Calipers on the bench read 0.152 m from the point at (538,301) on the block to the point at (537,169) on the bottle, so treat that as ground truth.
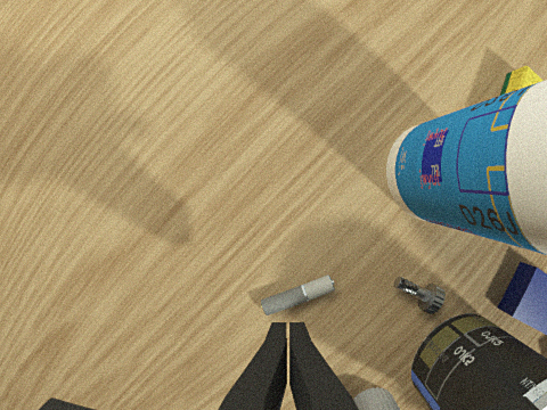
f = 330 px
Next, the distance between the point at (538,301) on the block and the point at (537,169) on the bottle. The straight-line distance between the point at (538,301) on the block and the point at (537,169) on the bottle is 0.152 m.
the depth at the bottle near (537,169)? The bottle near (537,169) is at a depth of 0.056 m.
